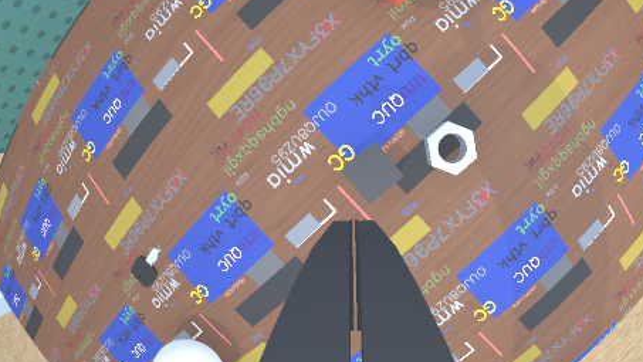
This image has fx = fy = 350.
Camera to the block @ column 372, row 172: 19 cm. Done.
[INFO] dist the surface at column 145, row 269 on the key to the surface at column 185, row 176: 9 cm
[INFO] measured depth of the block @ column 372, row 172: 19 cm
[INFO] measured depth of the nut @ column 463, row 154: 20 cm
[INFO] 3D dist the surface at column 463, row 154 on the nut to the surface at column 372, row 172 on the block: 6 cm
